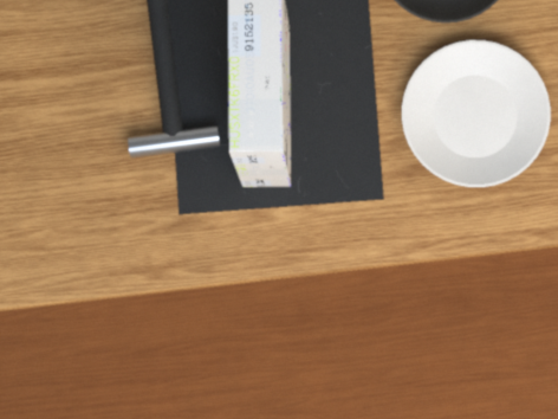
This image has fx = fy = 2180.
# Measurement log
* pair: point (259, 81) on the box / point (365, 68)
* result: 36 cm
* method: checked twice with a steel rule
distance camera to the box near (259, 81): 267 cm
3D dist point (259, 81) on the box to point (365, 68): 36 cm
